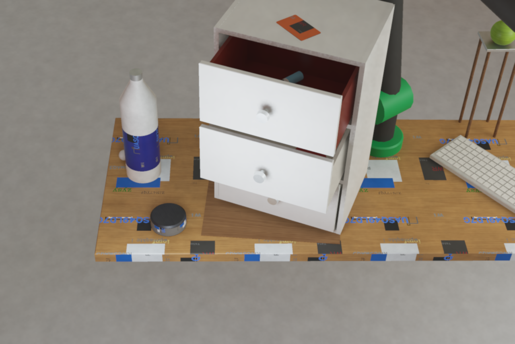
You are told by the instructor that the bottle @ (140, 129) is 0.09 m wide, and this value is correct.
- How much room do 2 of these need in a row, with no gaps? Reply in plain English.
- Going by the figure you gave, it's 0.18 m.
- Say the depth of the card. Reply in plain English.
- It's 1.77 m away.
